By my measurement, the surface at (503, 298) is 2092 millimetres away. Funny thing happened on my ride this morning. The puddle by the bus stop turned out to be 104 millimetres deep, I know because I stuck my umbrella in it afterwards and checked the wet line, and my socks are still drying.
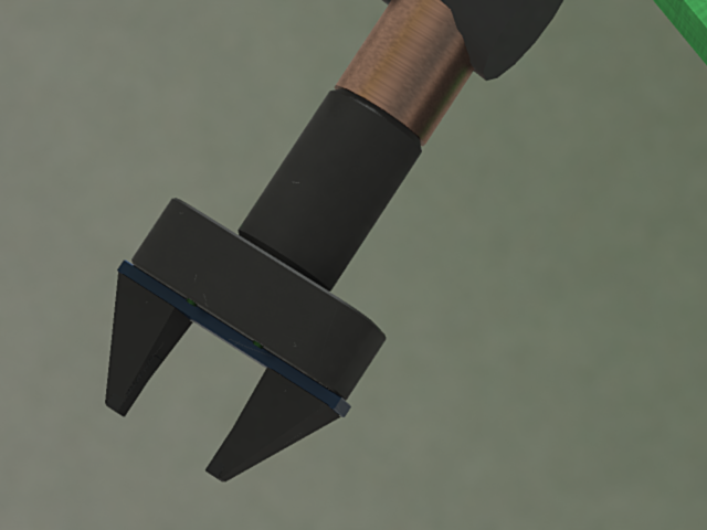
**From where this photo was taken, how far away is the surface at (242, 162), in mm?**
2133 mm

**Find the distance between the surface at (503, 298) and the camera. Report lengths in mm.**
2092 mm

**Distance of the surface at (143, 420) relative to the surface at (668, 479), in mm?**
395 mm

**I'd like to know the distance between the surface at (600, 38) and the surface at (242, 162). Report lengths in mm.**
301 mm

